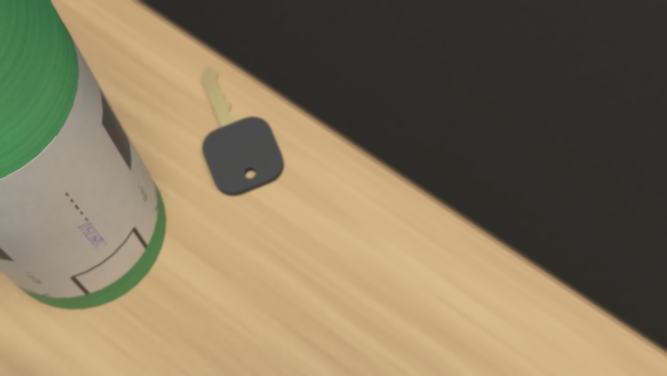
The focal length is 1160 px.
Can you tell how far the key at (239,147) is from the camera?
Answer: 16.1 in
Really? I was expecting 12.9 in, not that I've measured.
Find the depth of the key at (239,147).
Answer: 16.1 in
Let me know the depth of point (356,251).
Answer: 15.6 in
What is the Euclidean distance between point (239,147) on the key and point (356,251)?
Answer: 2.2 in
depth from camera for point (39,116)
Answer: 11.1 in
